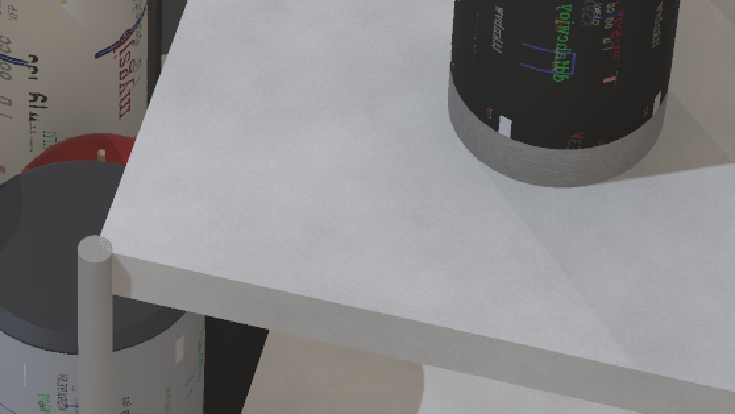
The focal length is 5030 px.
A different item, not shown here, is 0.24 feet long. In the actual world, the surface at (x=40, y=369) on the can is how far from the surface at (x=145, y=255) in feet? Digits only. 0.7
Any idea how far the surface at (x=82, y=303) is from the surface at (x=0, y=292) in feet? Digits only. 0.7
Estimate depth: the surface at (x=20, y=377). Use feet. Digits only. 4.9
